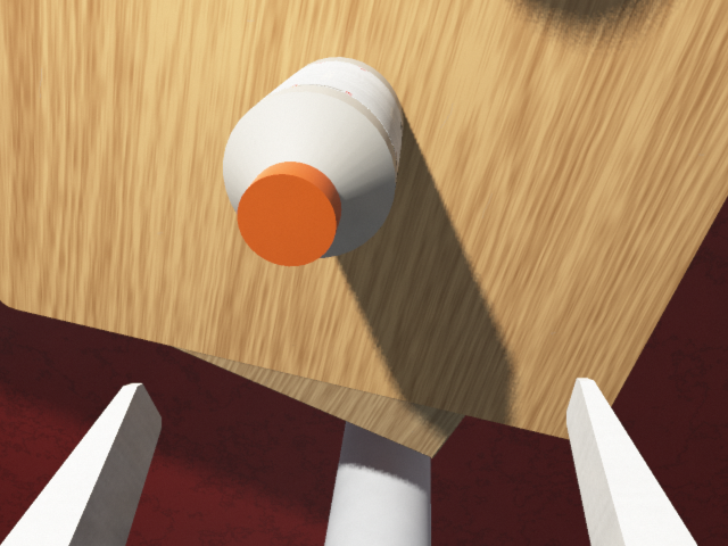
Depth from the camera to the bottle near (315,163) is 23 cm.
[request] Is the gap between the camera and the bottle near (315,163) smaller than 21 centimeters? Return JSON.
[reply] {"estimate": false}
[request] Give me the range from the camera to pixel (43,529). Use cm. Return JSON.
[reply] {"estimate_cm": 10.6}
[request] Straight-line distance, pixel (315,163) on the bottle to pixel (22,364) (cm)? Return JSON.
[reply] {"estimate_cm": 145.6}
